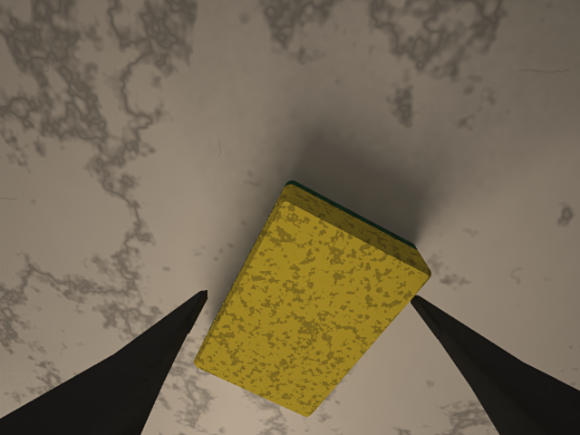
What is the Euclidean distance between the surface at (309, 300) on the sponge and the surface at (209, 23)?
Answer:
Around 0.123 meters, point to point.
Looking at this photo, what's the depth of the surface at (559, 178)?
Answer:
That's 0.126 meters.
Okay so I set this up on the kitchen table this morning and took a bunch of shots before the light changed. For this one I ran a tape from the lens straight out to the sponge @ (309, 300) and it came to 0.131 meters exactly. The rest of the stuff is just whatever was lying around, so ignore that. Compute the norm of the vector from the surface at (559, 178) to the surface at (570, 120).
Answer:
Straight line: 0.024 meters.
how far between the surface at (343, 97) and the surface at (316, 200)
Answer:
0.044 meters
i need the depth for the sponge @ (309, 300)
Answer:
From what you told me, 0.131 meters.
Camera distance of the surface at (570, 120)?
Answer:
The camera is 0.117 meters from the surface at (570, 120).
